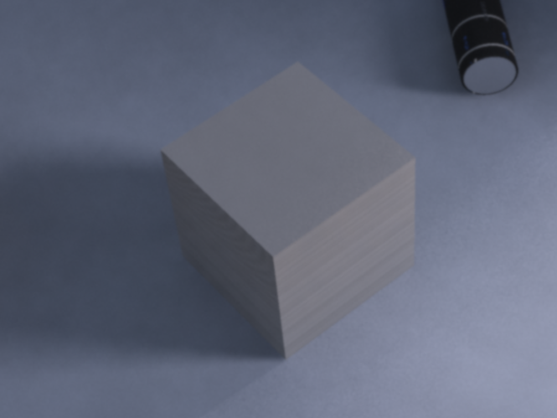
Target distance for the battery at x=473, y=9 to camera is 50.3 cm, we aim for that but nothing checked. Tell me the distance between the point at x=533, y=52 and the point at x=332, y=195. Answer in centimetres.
12.6
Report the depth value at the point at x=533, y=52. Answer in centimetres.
44.6
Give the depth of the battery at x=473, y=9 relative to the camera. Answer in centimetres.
43.5
